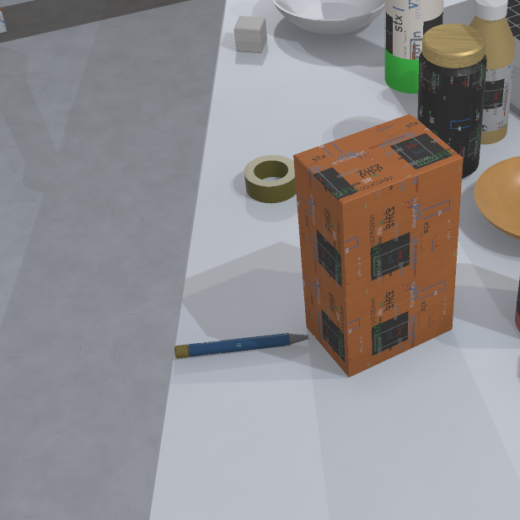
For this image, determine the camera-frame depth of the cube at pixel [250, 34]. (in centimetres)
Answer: 112 cm
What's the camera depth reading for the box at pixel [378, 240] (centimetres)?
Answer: 71 cm
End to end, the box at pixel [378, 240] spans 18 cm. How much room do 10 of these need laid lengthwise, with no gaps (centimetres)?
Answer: 180 cm
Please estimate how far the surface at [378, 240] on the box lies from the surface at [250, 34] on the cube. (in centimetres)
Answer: 51 cm
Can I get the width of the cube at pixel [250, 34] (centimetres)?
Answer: 3 cm
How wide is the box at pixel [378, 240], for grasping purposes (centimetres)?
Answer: 12 cm
